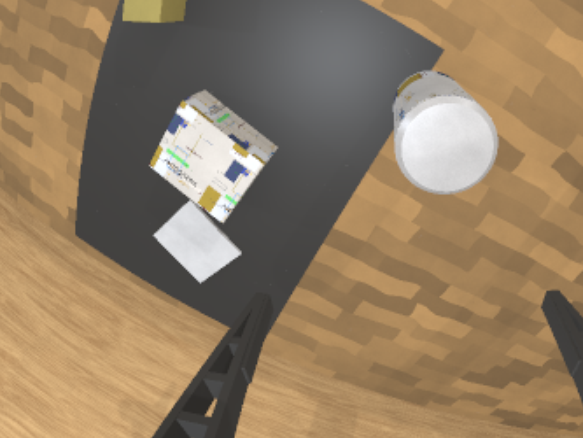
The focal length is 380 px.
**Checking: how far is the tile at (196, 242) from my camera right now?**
About 45.2 cm

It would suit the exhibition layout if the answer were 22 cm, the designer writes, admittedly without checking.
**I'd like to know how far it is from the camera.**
About 45.2 cm

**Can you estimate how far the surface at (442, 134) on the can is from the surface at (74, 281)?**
About 80.9 cm

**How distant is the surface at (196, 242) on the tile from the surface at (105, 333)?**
About 41.3 cm

